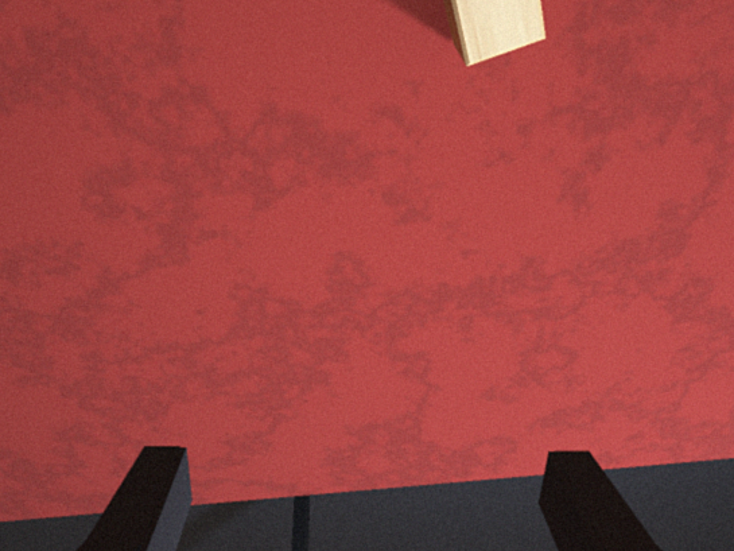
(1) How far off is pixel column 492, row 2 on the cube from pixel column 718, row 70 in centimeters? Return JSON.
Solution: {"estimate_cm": 9.3}
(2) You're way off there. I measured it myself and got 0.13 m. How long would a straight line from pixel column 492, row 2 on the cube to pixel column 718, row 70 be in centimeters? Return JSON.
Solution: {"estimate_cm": 13}
